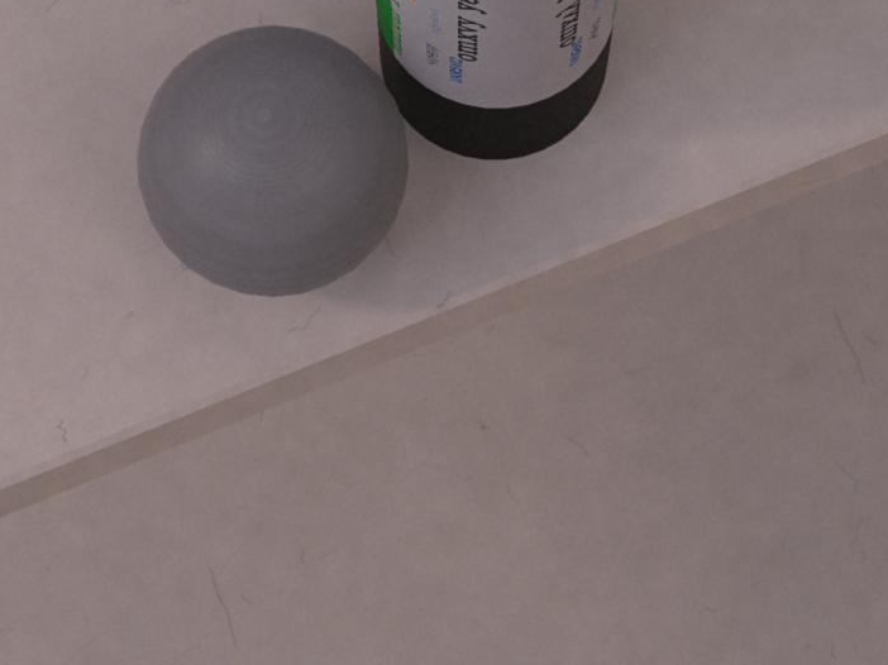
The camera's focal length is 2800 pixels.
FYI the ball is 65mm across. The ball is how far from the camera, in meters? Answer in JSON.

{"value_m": 0.657}

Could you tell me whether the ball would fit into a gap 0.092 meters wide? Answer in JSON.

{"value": true}

